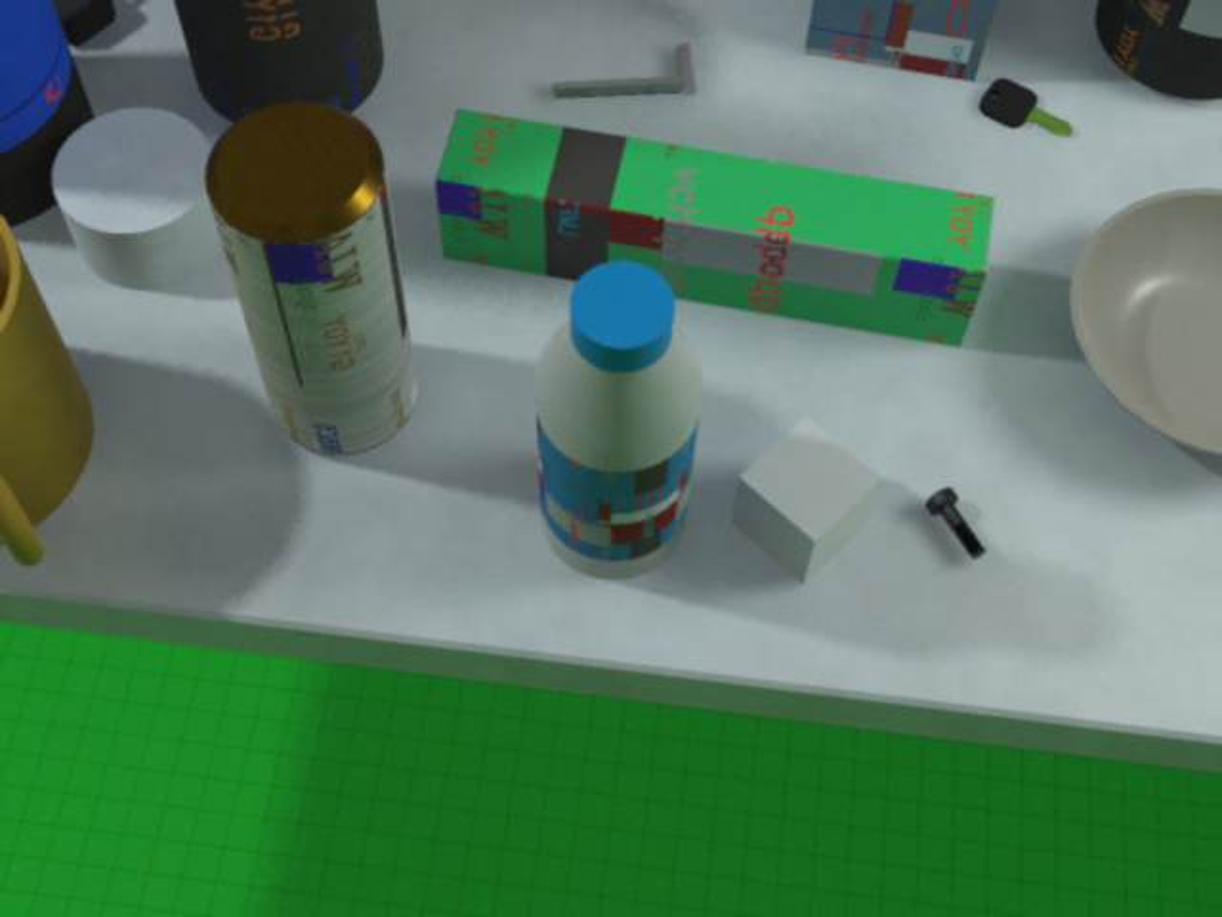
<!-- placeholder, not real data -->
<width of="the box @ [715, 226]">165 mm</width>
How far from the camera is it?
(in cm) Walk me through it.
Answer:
Real span ≈ 5.6 cm
Edge pixels: (698, 301), (723, 154)
Apparent span = √((723 − 698)² + (301 − 154)²) = 149 px
Focal length ≈ 1730 px
Depth = focal length × real span / apparent span = 1730 × 5.6 / 149 = 65.0 cm
